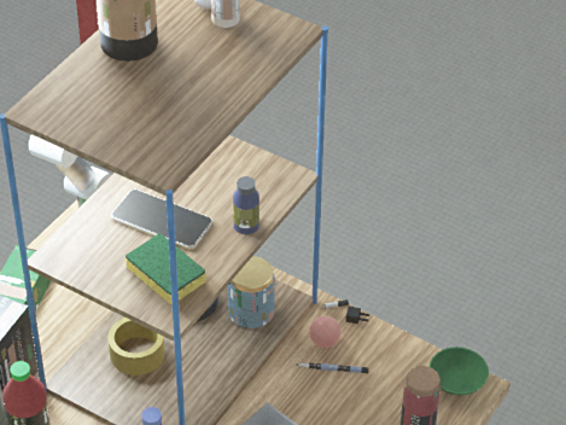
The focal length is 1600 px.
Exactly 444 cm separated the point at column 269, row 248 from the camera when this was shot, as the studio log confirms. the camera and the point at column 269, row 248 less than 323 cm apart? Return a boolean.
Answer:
false
